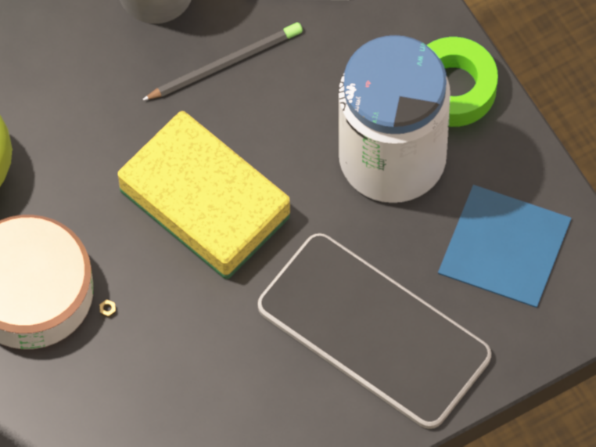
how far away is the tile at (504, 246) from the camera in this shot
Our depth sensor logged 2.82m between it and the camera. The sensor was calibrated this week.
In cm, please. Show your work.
Distance from the camera = 282.0 cm (given)
So the depth is 282.0 cm.
